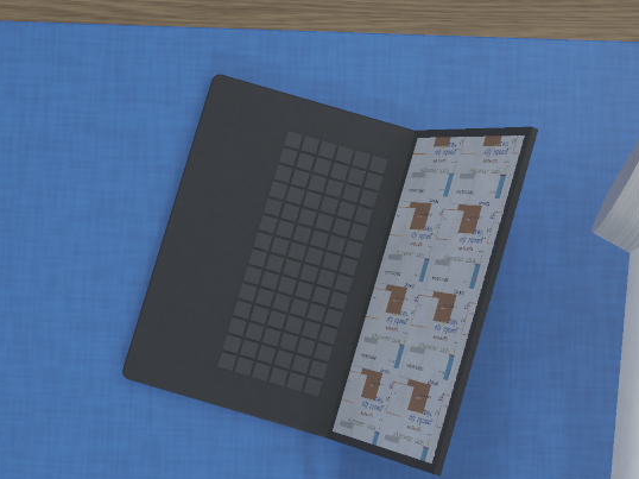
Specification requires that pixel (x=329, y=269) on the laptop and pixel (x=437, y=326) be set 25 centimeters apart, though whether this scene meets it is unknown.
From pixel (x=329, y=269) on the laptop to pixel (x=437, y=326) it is 18 centimeters.
